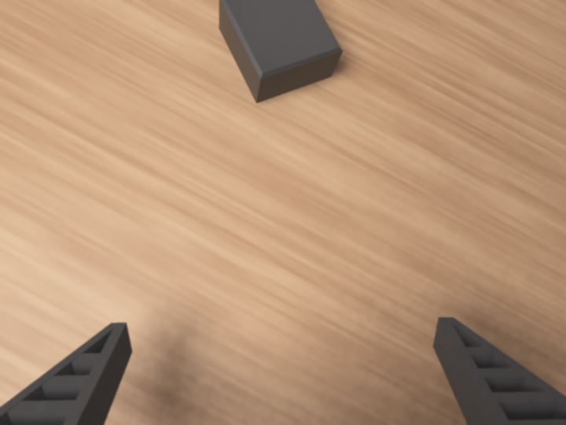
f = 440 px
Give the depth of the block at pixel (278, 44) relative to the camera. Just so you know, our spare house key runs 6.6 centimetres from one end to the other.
16.2 centimetres
